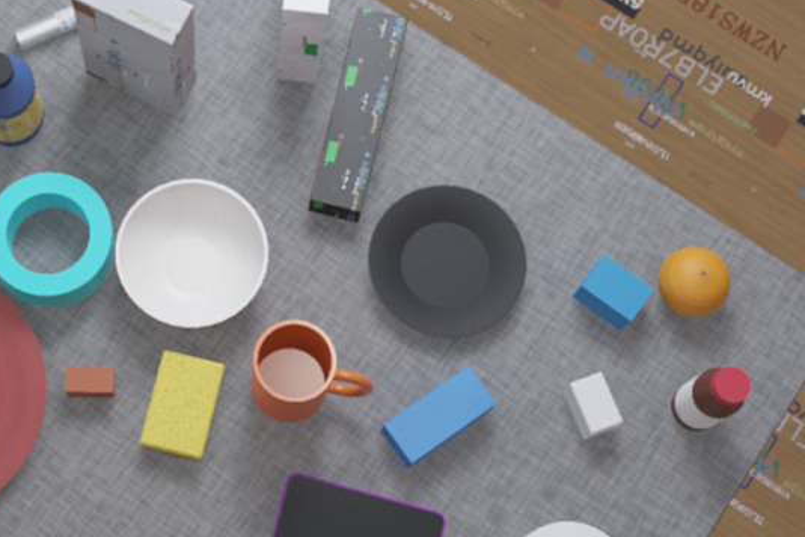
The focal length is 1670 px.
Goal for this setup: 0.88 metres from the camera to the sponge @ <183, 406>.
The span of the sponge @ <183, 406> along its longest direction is 0.09 metres.
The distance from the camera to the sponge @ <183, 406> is 1.47 metres.
